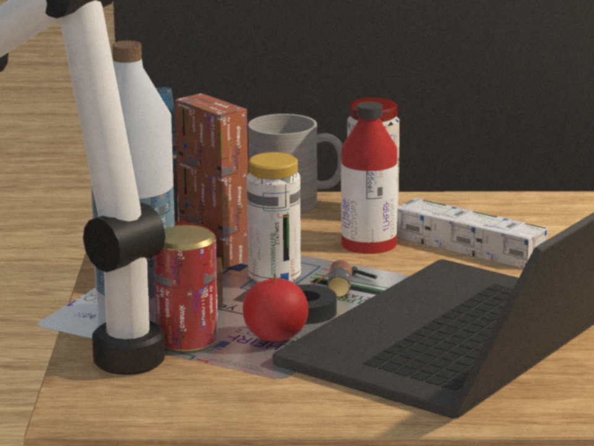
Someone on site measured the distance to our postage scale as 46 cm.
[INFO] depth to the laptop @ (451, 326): 206 cm
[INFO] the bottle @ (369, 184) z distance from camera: 227 cm
